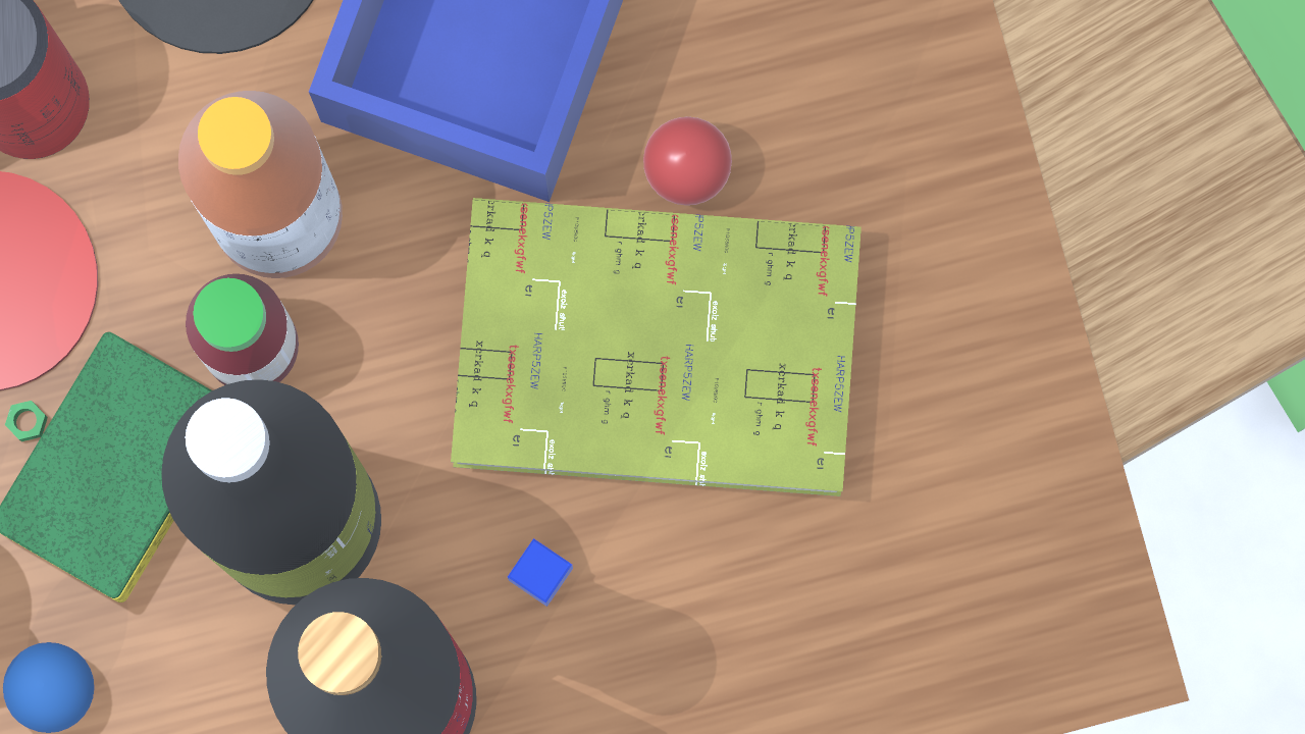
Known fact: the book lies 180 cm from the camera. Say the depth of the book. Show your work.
Distance from the camera ≈ 180.0 cm (as stated)
There's nothing to calculate: the depth is 180.0 cm.
